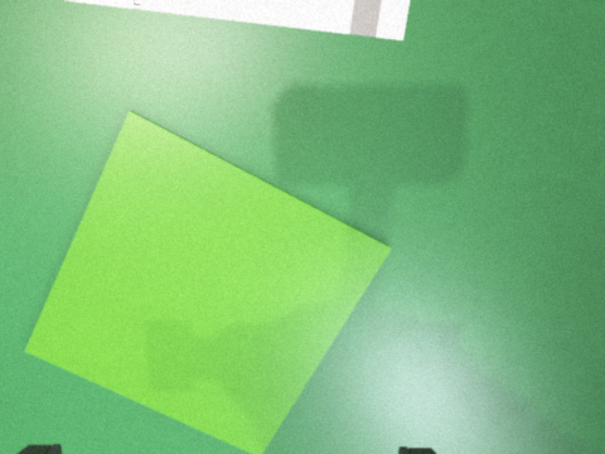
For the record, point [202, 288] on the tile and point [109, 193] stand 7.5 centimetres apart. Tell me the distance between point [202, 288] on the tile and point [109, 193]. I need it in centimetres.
7.5 centimetres
